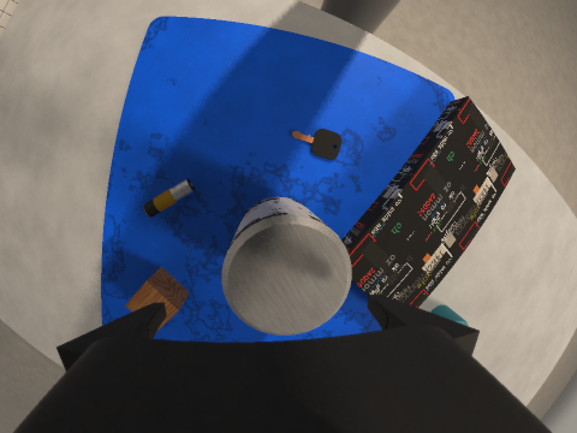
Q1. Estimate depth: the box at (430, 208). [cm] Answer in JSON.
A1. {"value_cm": 22.8}

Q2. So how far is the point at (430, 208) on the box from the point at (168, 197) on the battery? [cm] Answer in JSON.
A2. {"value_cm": 23.6}

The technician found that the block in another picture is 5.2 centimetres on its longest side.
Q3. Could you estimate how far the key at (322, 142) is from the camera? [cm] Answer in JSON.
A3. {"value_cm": 24}

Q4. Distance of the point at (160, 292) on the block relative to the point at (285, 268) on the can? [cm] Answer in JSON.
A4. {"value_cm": 13.6}

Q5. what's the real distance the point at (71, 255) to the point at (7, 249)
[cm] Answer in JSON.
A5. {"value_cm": 13.4}

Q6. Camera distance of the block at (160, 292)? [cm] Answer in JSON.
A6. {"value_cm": 21.4}

